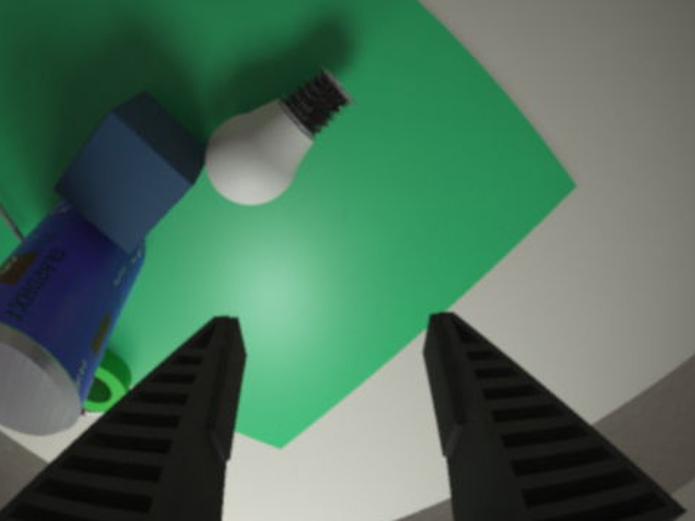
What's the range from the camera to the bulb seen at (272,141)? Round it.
7 in

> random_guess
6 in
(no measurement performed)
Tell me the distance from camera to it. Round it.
7 in

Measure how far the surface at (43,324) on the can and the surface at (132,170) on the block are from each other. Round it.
3 in

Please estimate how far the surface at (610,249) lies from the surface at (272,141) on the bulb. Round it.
10 in

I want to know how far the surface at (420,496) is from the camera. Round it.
17 in

